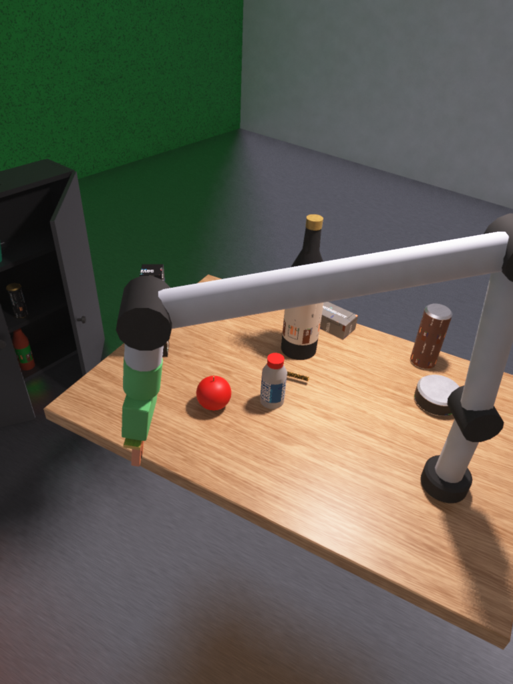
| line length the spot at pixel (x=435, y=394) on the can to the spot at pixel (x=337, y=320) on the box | 27 centimeters |
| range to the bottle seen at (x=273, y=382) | 94 centimeters |
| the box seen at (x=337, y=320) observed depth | 114 centimeters |
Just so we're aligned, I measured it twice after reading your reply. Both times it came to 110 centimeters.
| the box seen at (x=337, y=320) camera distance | 110 centimeters |
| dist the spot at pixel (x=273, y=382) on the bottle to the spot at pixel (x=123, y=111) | 353 centimeters |
